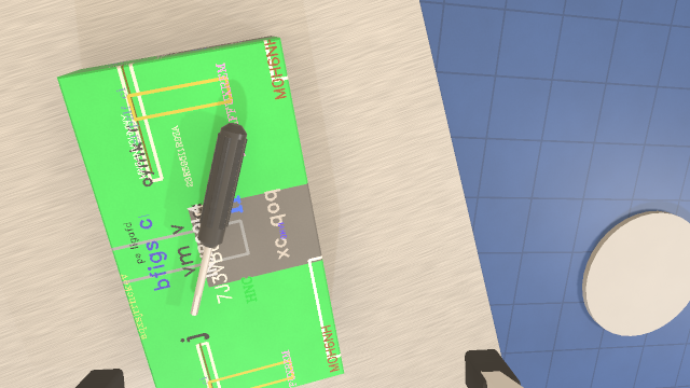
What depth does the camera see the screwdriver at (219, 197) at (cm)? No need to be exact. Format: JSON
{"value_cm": 24}
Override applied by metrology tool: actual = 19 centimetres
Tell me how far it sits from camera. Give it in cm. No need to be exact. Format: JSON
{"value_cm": 19}
